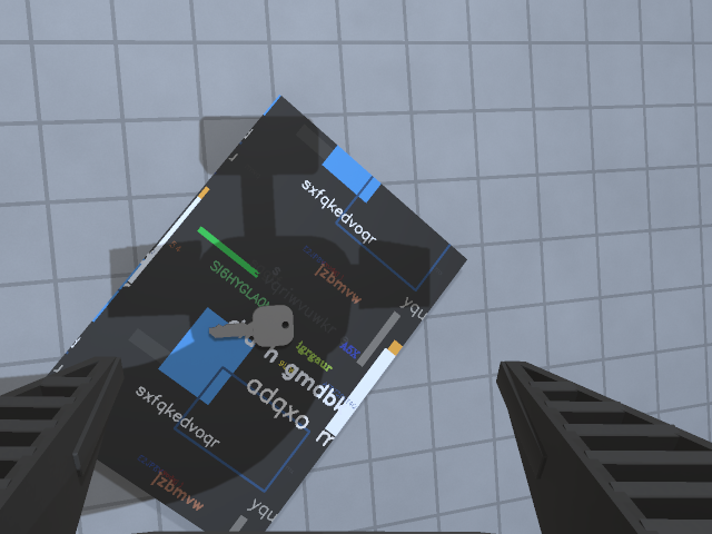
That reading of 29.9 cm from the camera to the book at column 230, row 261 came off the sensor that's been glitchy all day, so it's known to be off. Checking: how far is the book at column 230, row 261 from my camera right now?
30 cm
